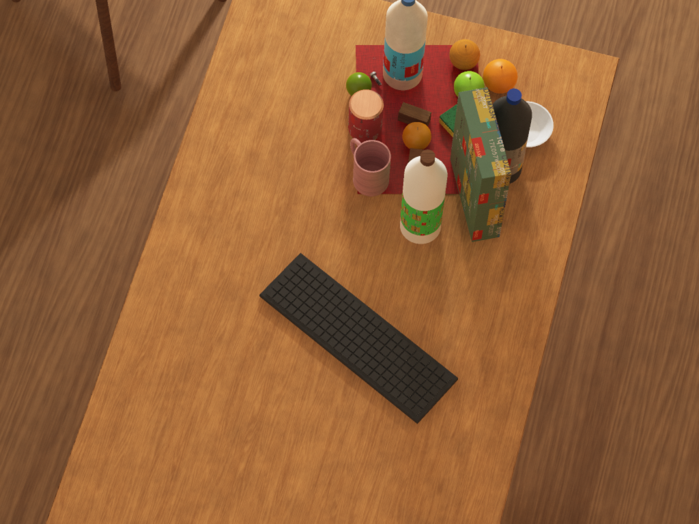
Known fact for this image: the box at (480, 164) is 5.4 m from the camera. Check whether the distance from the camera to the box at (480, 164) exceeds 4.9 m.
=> yes
